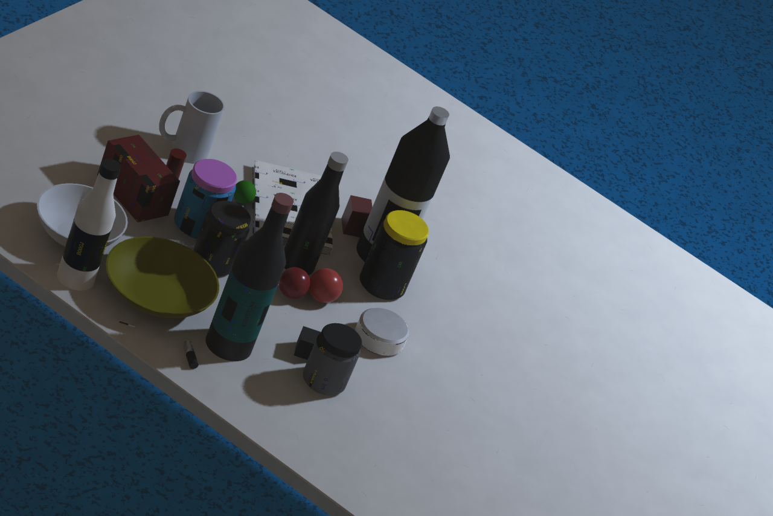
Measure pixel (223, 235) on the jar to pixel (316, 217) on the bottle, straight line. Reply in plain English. The distance from pixel (223, 235) on the jar to pixel (316, 217) on the bottle is 0.16 m.
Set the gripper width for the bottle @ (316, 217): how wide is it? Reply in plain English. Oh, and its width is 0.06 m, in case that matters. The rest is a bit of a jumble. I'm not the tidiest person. Measured across, the bottle @ (316, 217) comes to 0.06 m.
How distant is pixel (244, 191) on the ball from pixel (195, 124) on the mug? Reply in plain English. In the real scene, pixel (195, 124) on the mug and pixel (244, 191) on the ball are separated by 0.15 m, point to point.
